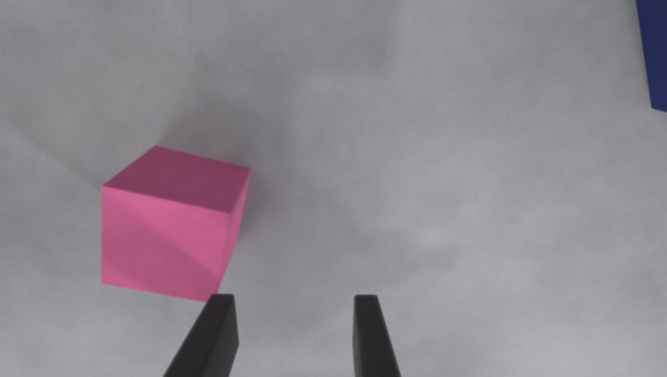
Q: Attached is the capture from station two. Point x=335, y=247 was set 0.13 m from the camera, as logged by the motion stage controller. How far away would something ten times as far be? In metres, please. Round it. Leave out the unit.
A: 1.3
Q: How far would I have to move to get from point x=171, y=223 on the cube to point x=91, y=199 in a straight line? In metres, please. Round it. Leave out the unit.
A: 0.05
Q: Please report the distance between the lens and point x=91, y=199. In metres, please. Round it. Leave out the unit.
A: 0.12
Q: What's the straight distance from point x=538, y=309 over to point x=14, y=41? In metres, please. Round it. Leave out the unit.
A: 0.2
